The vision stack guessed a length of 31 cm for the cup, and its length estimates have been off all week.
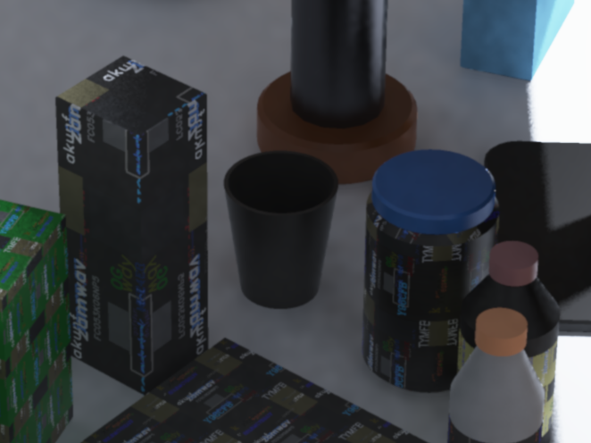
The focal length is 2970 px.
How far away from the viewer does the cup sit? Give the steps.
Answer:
Real size ≈ 10.8 cm
Opposite edges: (281, 151), (281, 308)
Size in the image = 308 - 151 = 157 px
Distance from the camera = focal length * real size / size in the image = 2970 * 10.8 / 157 = 204.3 cm
